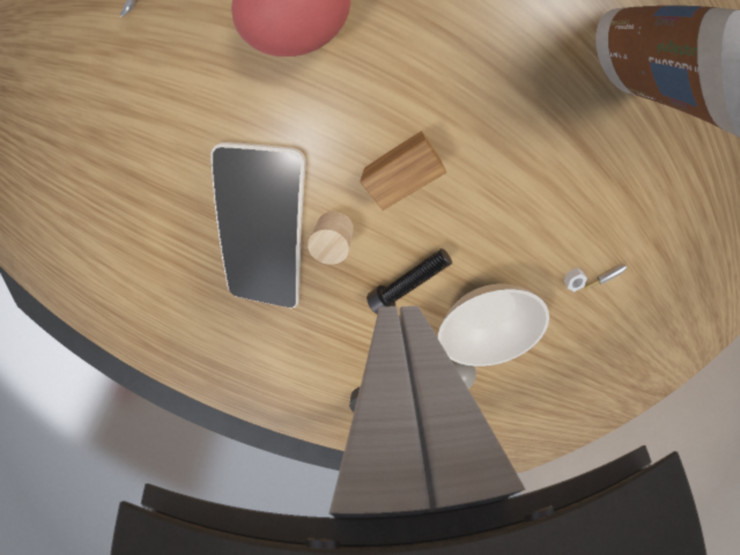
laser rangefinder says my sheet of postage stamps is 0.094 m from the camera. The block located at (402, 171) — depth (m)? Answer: 0.171 m
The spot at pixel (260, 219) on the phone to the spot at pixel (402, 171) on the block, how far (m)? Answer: 0.121 m
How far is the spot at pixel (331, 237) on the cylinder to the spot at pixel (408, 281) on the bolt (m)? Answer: 0.074 m
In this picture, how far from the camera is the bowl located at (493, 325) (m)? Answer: 0.288 m
